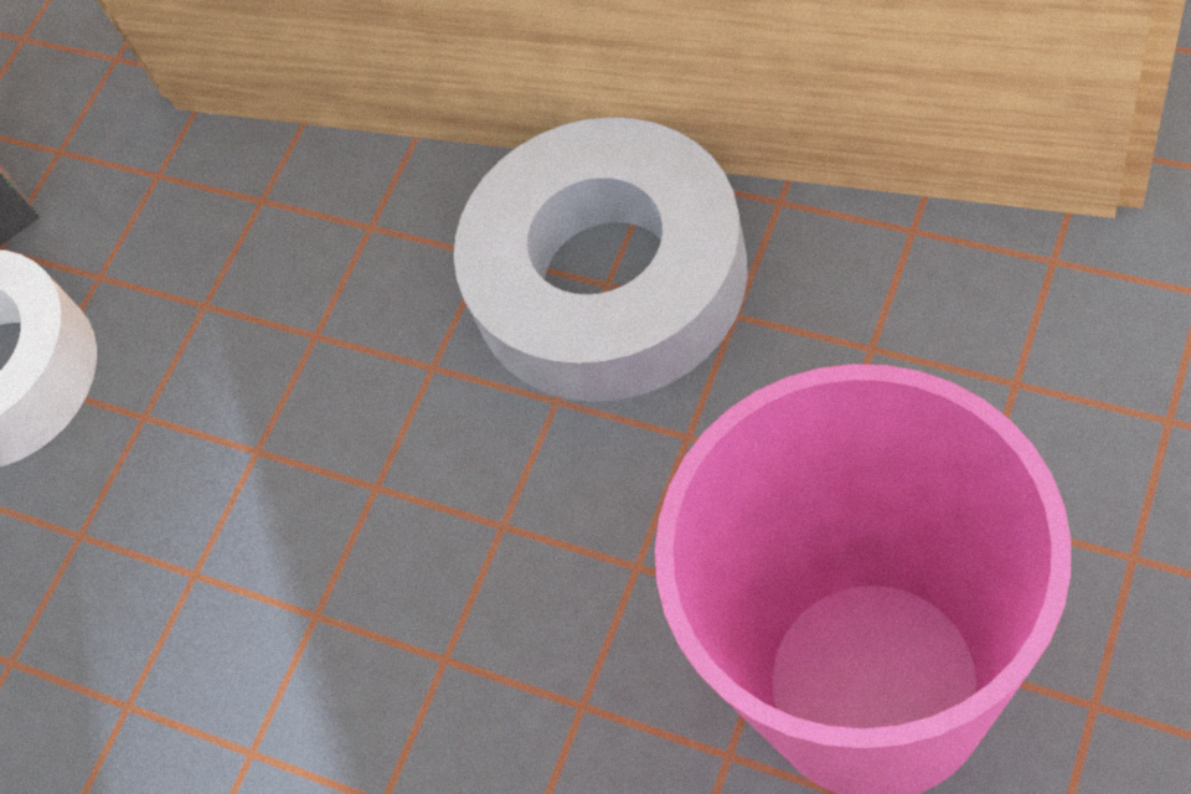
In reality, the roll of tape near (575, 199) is 66 millimetres wide.
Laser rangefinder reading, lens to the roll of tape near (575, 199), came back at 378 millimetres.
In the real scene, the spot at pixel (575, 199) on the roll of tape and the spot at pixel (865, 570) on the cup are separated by 116 millimetres, point to point.
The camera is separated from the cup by 324 millimetres.
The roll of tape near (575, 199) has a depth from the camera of 378 millimetres.
